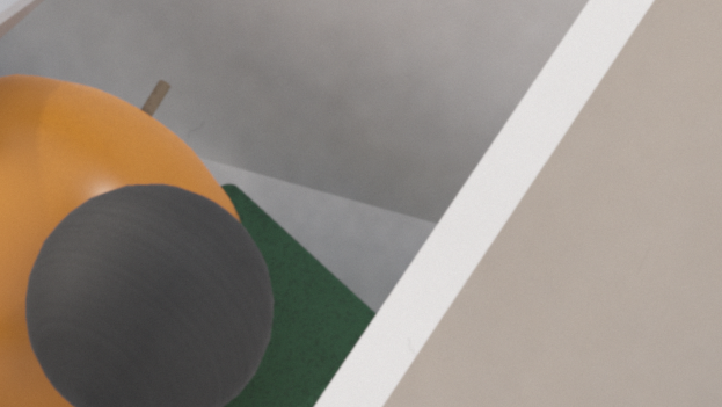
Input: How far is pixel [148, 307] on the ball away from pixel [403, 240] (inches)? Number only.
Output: 6.3
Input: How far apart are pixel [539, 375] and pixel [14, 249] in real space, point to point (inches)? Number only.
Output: 3.9
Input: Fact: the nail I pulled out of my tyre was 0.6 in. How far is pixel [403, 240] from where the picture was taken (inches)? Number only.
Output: 38.4
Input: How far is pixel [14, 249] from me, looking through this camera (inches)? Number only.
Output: 33.8
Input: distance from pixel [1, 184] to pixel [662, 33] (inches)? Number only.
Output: 4.8
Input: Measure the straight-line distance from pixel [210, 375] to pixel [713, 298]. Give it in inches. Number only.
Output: 3.9
